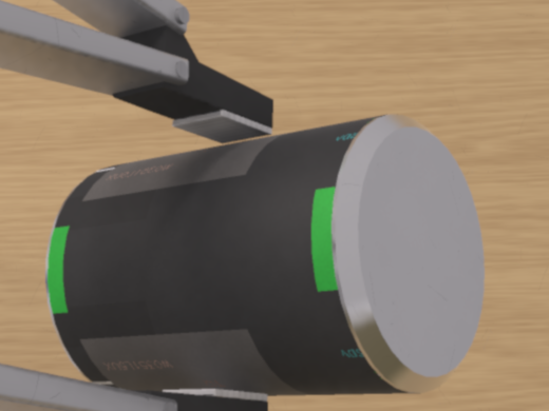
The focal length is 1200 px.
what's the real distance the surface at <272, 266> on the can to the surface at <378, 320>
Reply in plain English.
About 30 mm.
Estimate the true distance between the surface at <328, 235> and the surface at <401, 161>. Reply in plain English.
Close to 34 mm.
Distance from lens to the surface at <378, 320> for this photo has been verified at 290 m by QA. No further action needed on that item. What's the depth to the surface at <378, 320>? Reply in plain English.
I think there's been a mix-up: it looks like 294 mm, not 290 m.
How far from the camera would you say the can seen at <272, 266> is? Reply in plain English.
About 300 mm from the camera.
